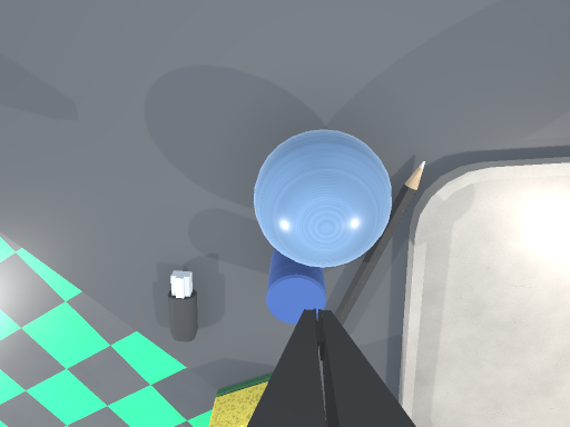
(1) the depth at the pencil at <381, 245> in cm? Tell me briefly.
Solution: The camera is 21.8 cm from the pencil at <381, 245>.
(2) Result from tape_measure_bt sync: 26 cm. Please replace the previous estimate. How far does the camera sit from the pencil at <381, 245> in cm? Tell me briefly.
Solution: I'll go with the given 26 cm.
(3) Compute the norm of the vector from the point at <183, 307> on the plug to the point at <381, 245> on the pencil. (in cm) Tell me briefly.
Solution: 15.6 cm
